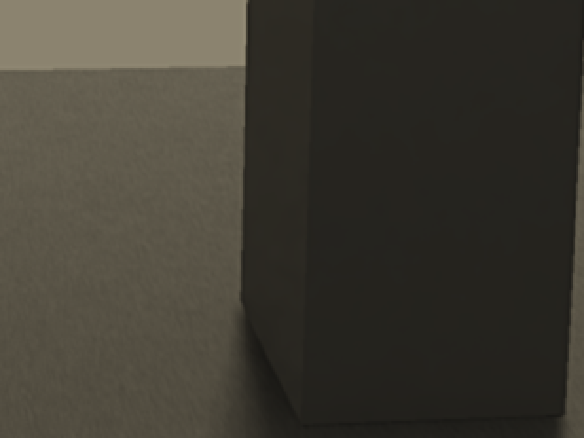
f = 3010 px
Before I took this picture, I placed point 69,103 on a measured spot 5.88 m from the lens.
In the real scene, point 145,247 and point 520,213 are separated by 0.99 m, point to point.
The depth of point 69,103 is 5.88 m.
